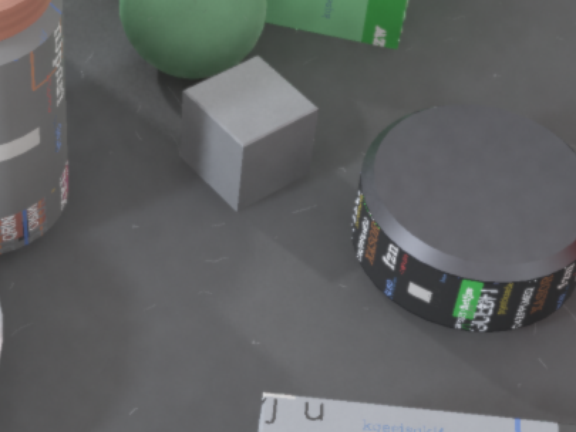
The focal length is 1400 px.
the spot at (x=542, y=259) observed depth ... 0.46 m
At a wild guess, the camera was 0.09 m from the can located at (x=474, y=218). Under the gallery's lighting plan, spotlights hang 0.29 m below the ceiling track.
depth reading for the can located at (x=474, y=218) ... 0.47 m
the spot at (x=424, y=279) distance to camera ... 0.47 m
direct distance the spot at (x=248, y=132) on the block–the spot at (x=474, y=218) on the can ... 0.08 m
